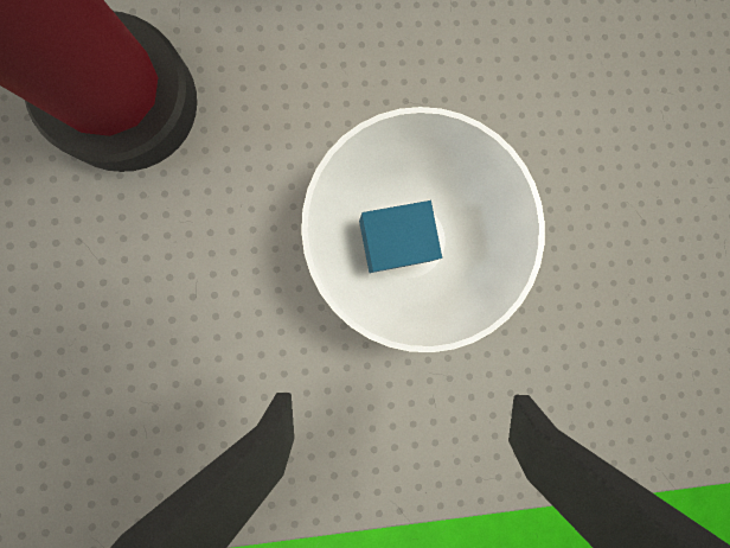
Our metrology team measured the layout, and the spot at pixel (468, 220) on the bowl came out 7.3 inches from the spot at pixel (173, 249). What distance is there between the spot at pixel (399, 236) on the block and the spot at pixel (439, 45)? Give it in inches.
~5.6 inches

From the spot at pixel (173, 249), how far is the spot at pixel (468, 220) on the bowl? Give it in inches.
7.3 inches

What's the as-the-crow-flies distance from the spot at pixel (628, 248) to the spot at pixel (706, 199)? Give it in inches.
~2.7 inches

